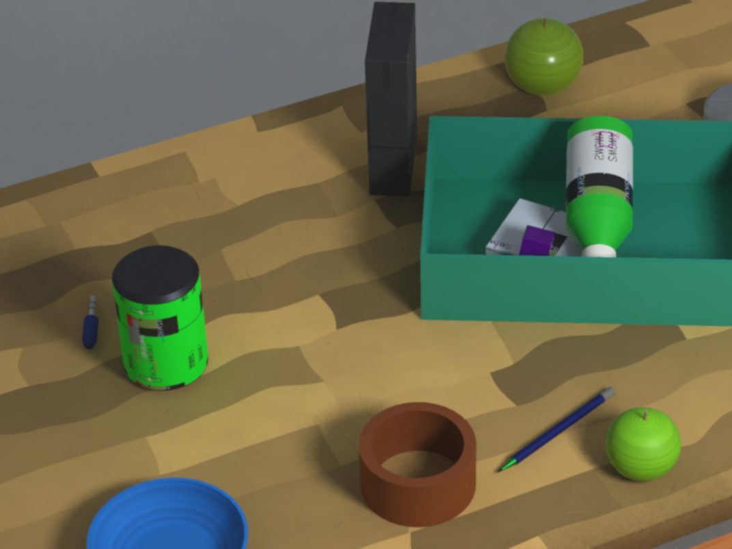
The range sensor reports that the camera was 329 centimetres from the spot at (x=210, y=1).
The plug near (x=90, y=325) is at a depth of 188 centimetres.
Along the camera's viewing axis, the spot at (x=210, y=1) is 329 centimetres out.
